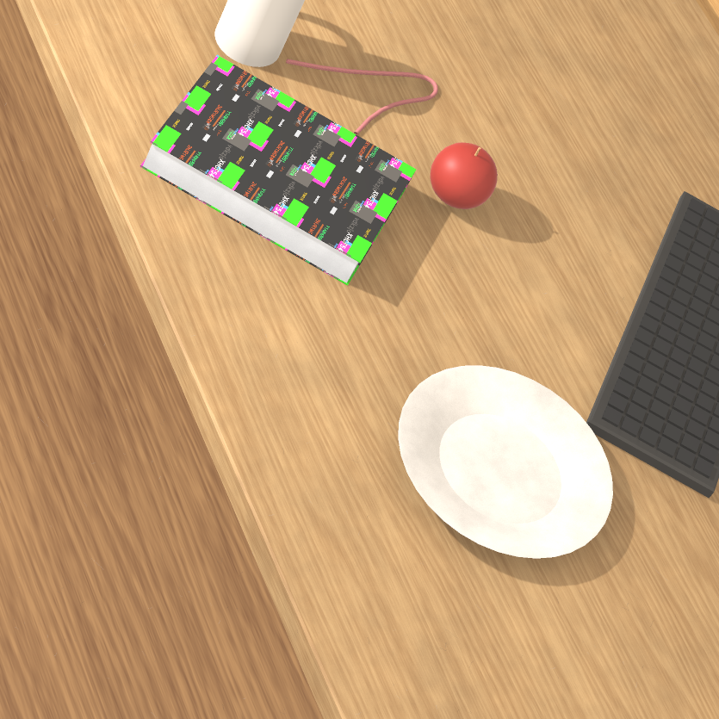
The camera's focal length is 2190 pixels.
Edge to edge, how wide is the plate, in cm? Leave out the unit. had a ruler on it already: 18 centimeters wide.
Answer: 18
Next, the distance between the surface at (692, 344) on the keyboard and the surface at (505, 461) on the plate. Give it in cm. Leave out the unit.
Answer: 24
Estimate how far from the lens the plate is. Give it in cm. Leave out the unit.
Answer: 171
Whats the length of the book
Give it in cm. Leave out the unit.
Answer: 19
